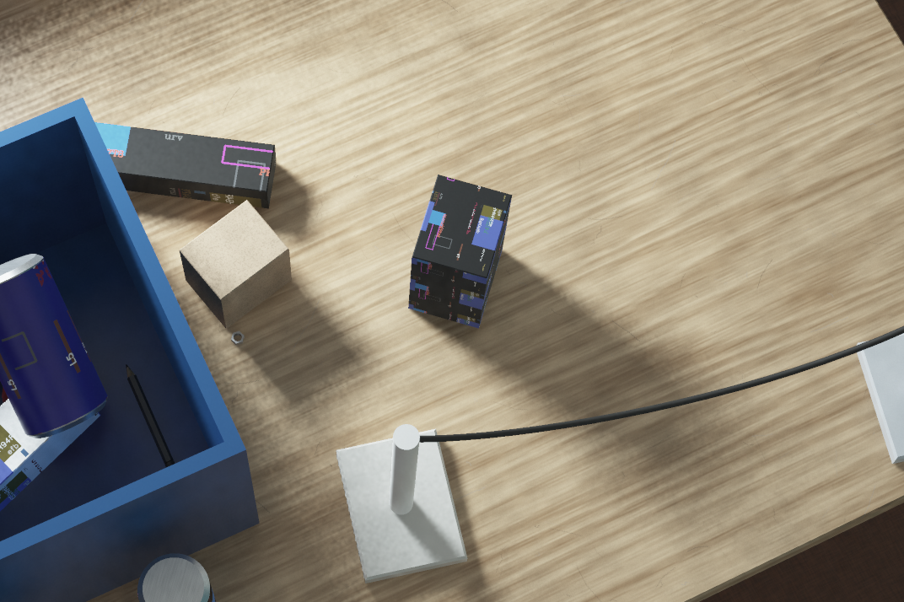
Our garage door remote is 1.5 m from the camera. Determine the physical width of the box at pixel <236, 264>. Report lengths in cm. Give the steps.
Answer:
Distance ≈ 172.3 cm
Edge pixels: (197, 293), (276, 233)
Apparent size = √((276 − 197)² + (293 − 233)²) = 99 px
Focal length ≈ 2140 px
Physical size = distance × apparent size / focal length = 172.3 × 99 / 2140 = 8.0 cm
